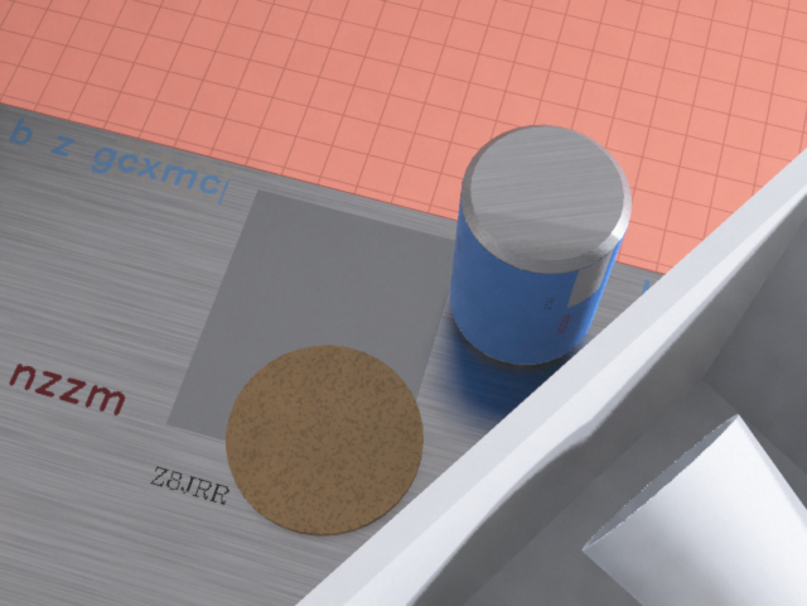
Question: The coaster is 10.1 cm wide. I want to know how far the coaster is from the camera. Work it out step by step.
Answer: Real size ≈ 10.1 cm, as given
Opposite edges: (255, 509), (393, 371)
Size in the image = sqrt((393 - 255)^2 + (509 - 371)^2) = 195 px
Focal length ≈ 1210 px
Depth = focal length * real size / size in the image = 1210 * 10.1 / 195 = 62.7 cm
